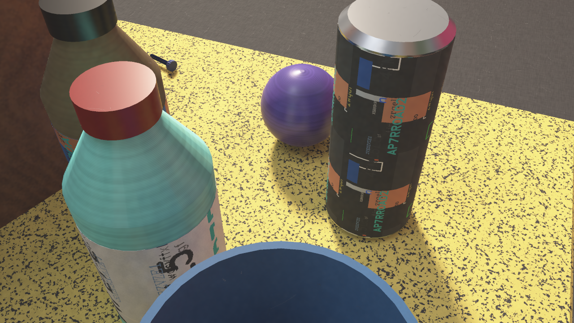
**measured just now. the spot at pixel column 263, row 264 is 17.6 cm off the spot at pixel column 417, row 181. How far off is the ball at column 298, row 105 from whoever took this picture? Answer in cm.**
41 cm

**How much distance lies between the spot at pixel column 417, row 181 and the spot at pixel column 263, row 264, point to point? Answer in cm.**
17.6 cm

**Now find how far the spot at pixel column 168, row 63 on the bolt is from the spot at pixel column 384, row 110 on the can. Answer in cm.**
30.8 cm

